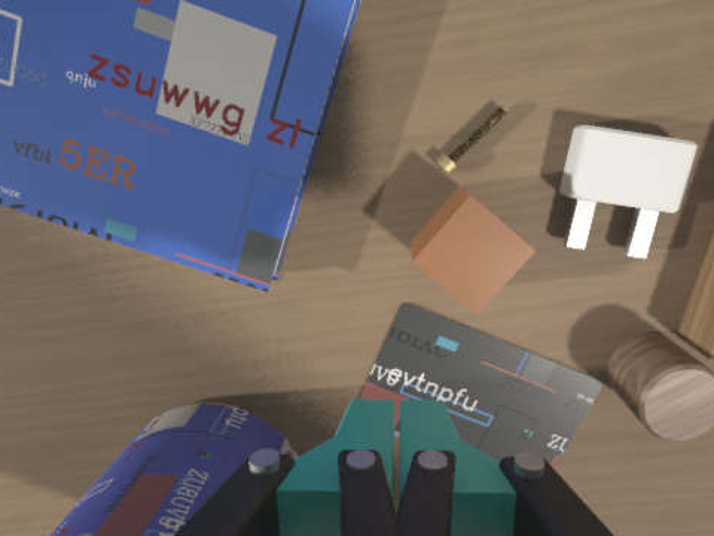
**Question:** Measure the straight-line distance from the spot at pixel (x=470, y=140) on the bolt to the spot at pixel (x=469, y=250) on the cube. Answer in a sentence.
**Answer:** A string stretched from the spot at pixel (x=470, y=140) on the bolt to the spot at pixel (x=469, y=250) on the cube would measure 1.6 inches.

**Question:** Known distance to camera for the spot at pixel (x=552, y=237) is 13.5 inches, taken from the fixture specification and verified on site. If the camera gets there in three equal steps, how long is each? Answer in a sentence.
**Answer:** It works out to 4.5 inches.

